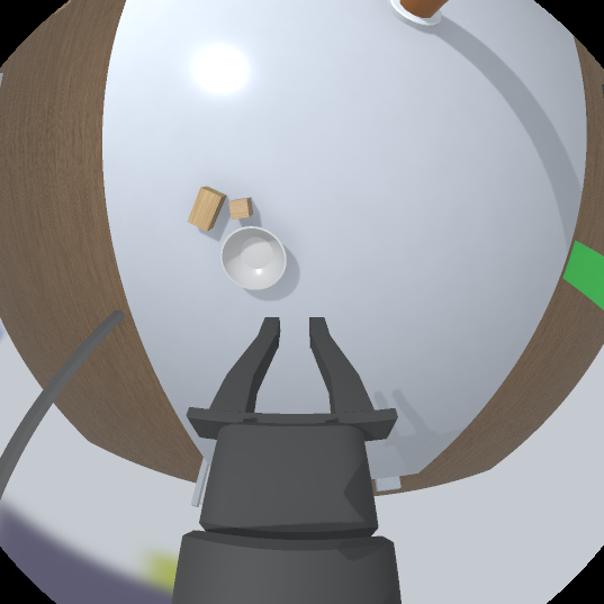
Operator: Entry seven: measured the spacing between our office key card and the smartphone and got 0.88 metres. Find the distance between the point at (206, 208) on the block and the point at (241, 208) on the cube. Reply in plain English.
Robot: Roughly 0.056 metres.
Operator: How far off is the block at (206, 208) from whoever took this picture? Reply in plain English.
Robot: Roughly 0.322 metres from the viewpoint.
